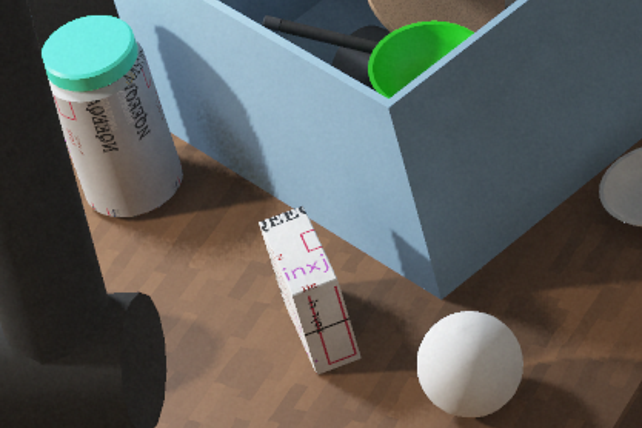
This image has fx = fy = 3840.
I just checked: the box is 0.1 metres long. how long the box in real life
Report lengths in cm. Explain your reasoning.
Physical size: about 10.0 cm (your figure)
Answer: 10.0 cm
